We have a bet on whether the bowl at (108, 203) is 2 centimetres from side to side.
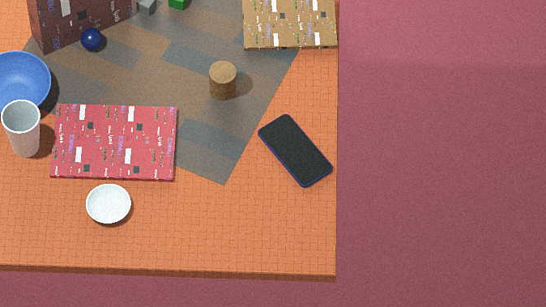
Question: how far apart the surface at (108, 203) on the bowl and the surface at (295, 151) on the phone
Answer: 36 centimetres

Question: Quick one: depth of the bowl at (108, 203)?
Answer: 349 centimetres

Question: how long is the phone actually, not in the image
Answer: 15 centimetres

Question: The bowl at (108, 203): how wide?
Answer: 8 centimetres

